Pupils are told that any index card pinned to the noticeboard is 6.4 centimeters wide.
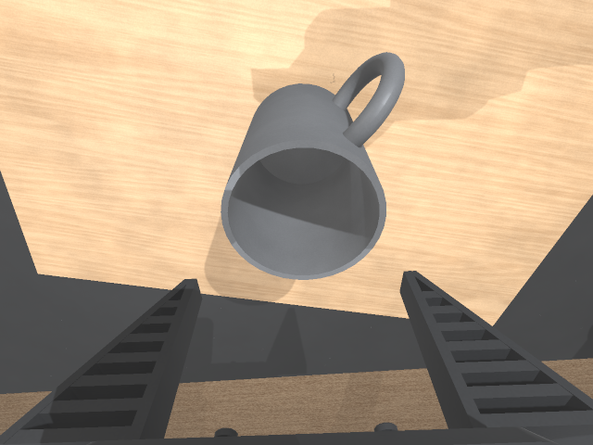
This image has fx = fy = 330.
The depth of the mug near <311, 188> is 23.7 centimeters.
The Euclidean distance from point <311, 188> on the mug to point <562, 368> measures 230.4 centimeters.
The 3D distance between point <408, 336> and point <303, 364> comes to 12.2 centimeters.
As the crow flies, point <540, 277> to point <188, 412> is 233.2 centimeters.
